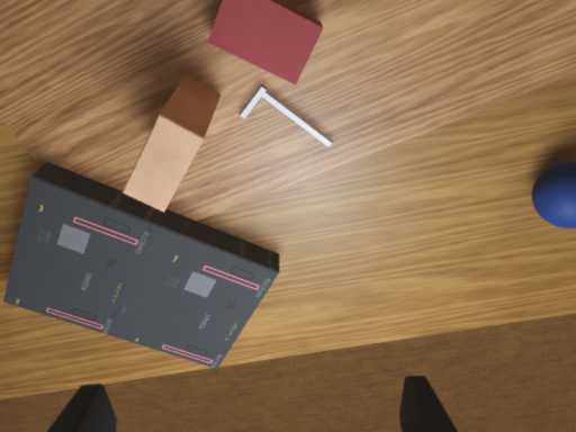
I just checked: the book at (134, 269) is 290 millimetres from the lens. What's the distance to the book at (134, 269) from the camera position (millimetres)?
290
